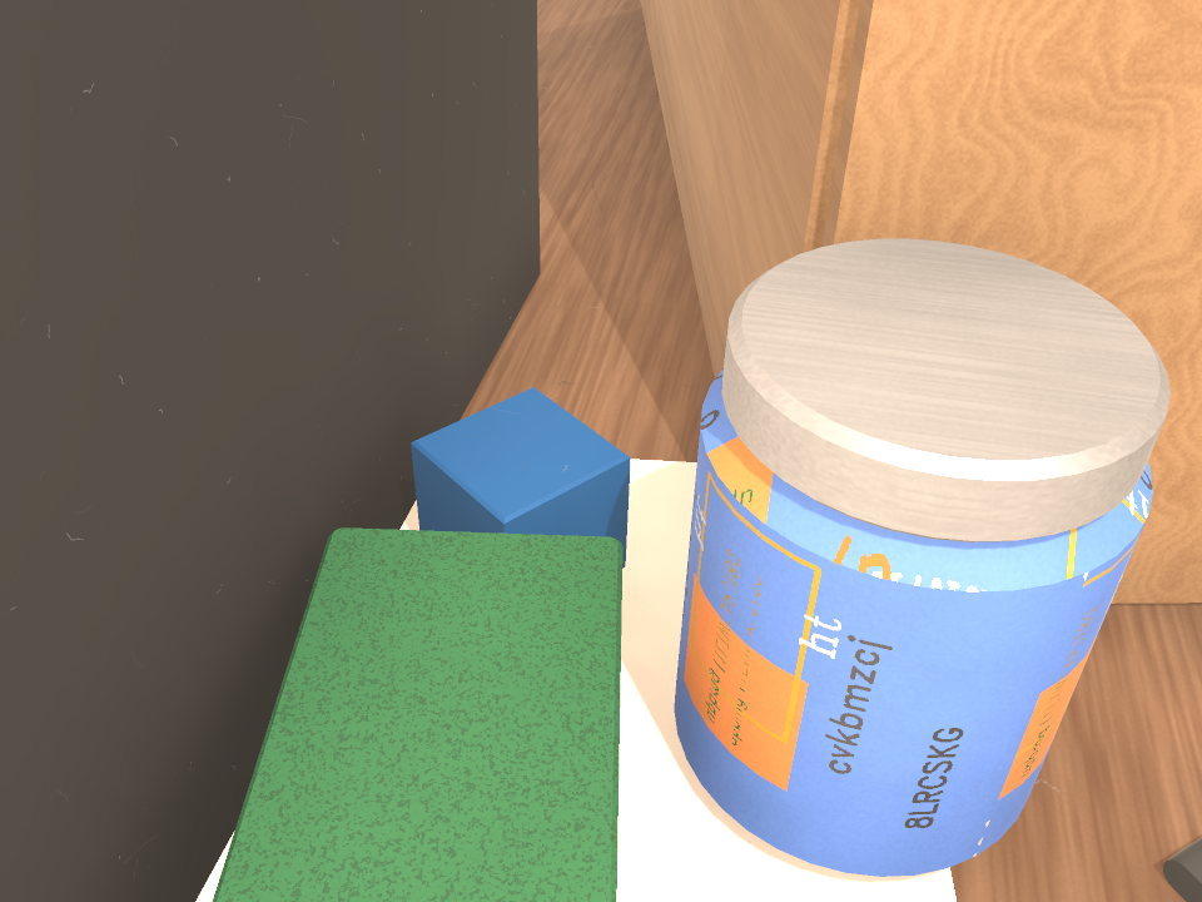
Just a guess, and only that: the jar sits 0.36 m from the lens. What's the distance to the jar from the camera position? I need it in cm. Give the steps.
True size ≈ 6.7 cm
Edge pixels: (692, 519), (1113, 596)
Size in pixels = √((1113 − 692)² + (596 − 519)²) = 428 px
Focal length ≈ 1140 px
Distance from the camera = focal length × true size ÷ size in pixels = 1140 × 6.7 ÷ 428 = 17.8 cm
